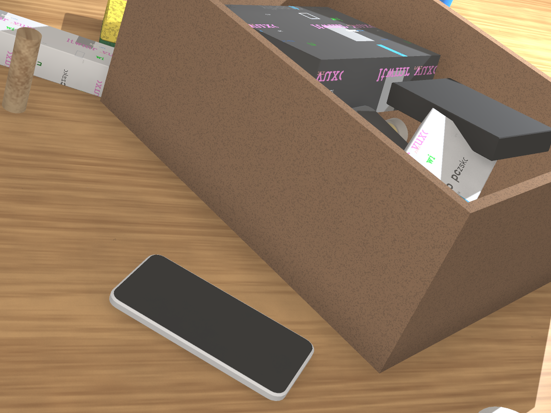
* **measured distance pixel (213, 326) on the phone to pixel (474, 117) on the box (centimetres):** 31
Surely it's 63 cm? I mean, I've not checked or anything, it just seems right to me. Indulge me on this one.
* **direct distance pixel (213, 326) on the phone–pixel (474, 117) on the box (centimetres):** 31
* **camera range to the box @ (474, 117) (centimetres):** 87
